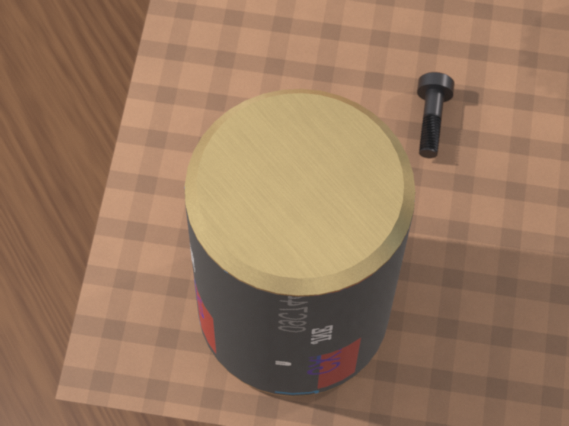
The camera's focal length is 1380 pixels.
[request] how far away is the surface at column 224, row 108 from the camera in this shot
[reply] ~576 mm
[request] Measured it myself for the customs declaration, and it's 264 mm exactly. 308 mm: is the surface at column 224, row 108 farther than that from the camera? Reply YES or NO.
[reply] NO
